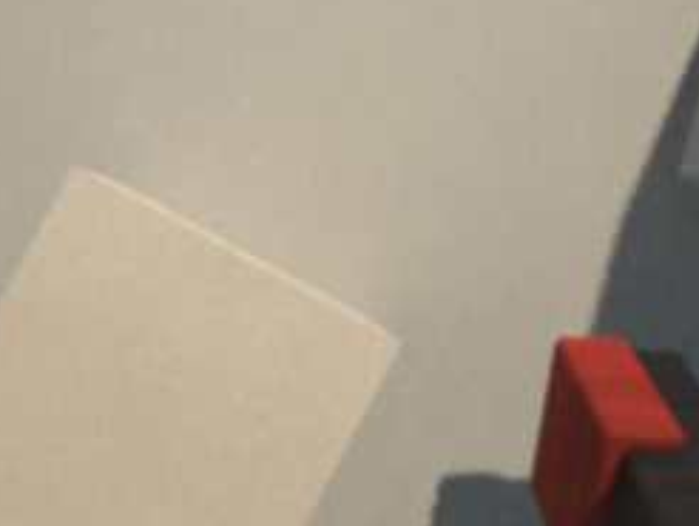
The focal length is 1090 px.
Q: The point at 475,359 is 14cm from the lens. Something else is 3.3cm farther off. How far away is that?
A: 17.3cm
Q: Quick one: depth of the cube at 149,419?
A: 10.2cm
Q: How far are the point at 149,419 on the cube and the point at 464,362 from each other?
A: 5cm
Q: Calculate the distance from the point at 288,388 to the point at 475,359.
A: 4.2cm
